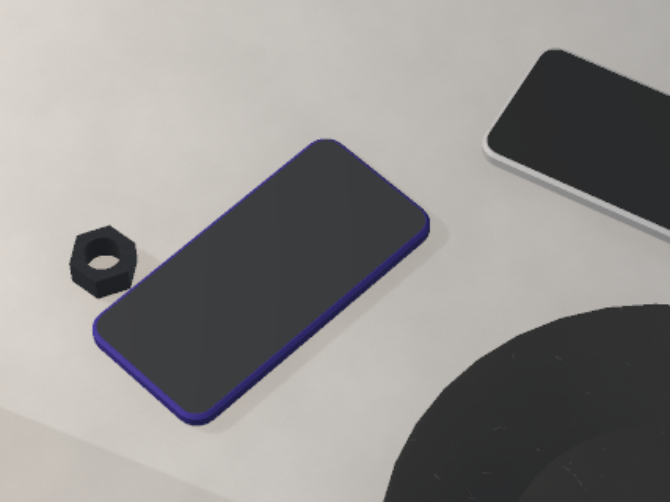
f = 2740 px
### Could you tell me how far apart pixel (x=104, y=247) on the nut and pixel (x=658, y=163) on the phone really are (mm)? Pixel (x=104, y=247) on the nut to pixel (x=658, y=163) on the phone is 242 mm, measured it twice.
242 mm.

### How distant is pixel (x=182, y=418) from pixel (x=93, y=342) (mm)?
56 mm.

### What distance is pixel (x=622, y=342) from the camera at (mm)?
1128 mm.

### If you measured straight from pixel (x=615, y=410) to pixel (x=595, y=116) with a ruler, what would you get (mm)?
149 mm.

